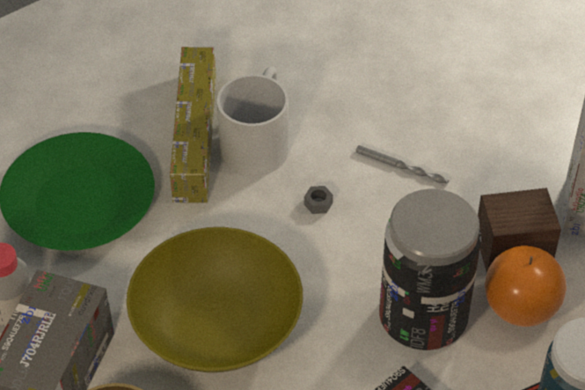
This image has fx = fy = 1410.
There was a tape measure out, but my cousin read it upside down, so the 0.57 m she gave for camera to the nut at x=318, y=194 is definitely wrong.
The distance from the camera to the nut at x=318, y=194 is 1.44 m.
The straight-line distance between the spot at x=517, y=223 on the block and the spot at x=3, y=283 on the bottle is 0.49 m.
